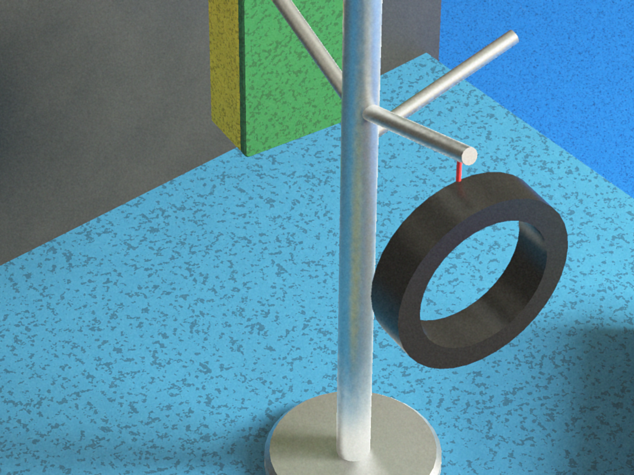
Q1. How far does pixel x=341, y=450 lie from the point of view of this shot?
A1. 1.47 m

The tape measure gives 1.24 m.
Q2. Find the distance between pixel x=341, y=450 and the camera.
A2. 1.24 m

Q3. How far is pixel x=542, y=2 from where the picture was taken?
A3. 2.47 m

